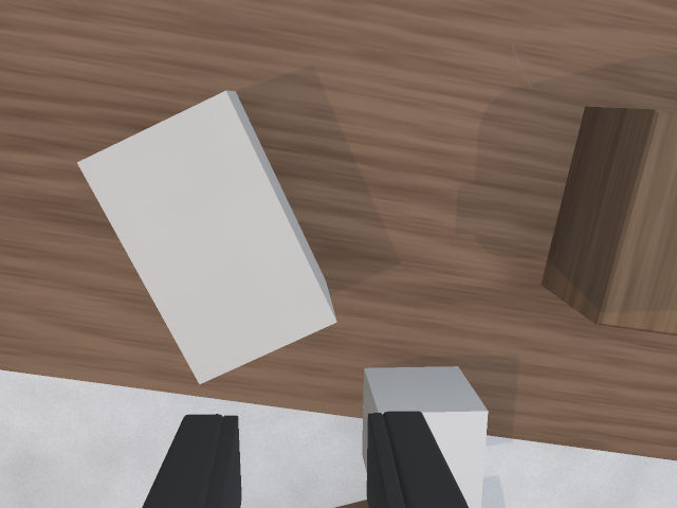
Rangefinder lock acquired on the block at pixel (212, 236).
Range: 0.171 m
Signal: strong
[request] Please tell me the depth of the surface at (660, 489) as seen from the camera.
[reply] 0.252 m
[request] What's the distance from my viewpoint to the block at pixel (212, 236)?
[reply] 0.171 m
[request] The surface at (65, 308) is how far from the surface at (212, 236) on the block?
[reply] 0.075 m
